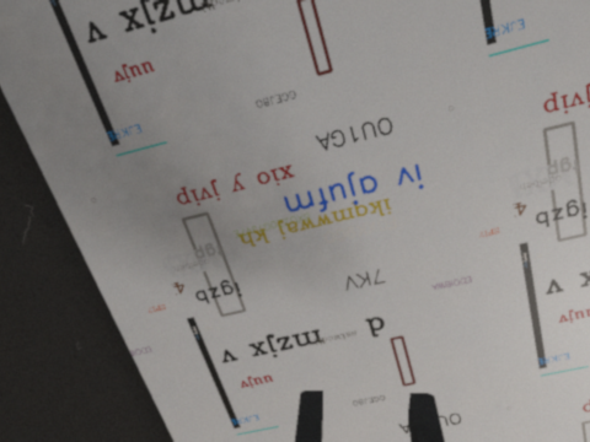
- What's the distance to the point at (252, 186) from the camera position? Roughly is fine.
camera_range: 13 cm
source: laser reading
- Seen from the camera, the point at (252, 186) lies at a depth of 13 cm.
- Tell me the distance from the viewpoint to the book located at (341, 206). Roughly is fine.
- The camera depth at the book located at (341, 206) is 13 cm.
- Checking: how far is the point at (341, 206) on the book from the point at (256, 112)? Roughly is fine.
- In the real scene, the point at (341, 206) on the book and the point at (256, 112) are separated by 3 cm, point to point.
